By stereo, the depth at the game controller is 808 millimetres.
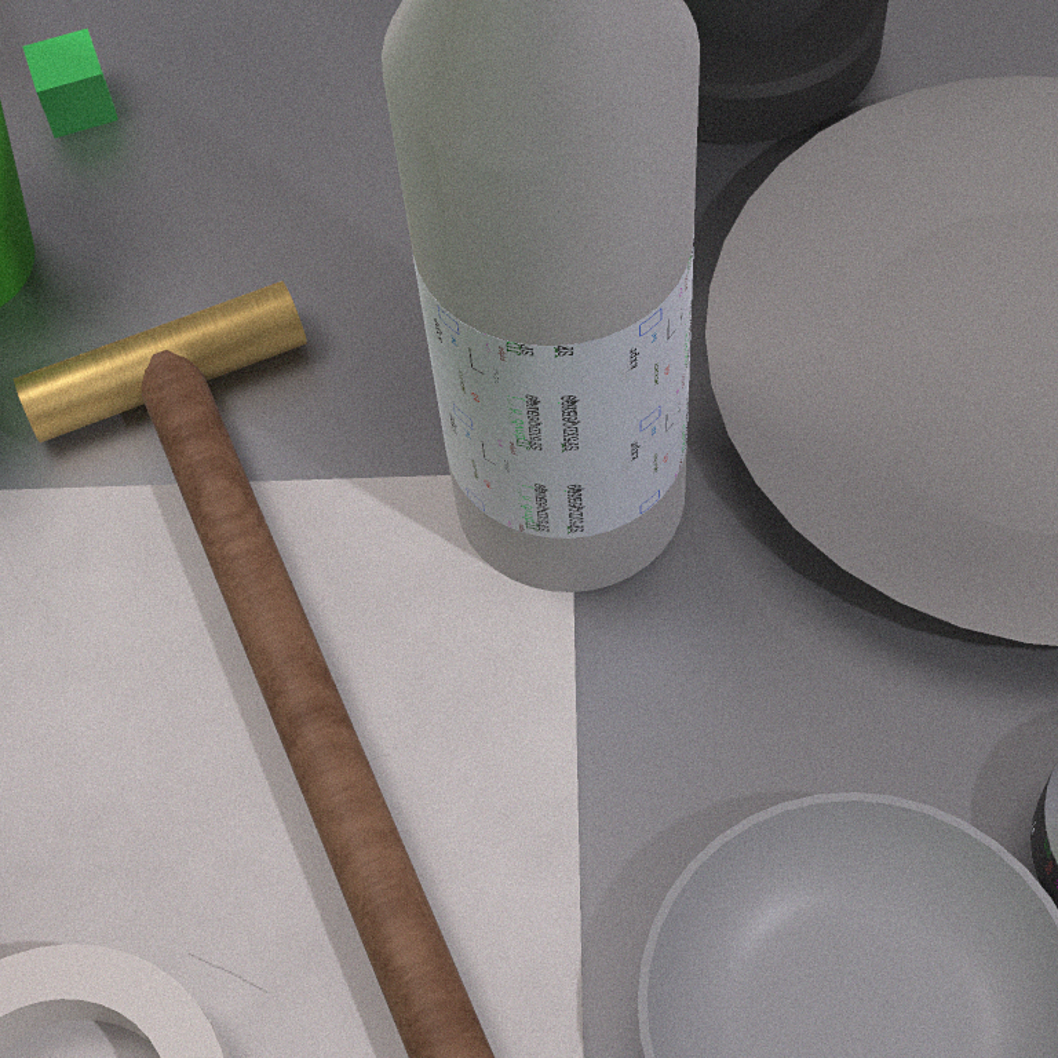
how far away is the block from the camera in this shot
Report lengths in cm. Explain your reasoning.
Physical span ≈ 2.9 cm
Edges: (37, 94), (102, 72)
Span in pixels = √((102 − 37)² + (94 − 72)²) = 69 px
Focal length ≈ 1890 px
Distance = focal length × physical span / span in pixels = 1890 × 2.9 / 69 = 79.4 cm
